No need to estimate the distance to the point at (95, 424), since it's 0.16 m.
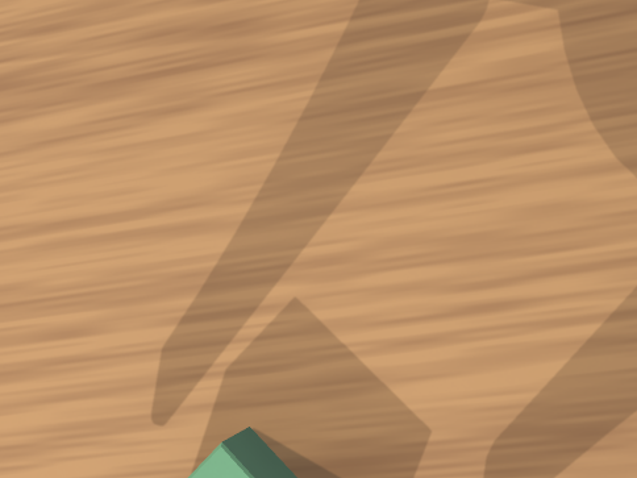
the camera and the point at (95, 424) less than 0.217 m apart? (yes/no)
yes
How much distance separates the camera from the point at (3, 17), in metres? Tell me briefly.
The range from the camera to the point at (3, 17) is 0.178 m.
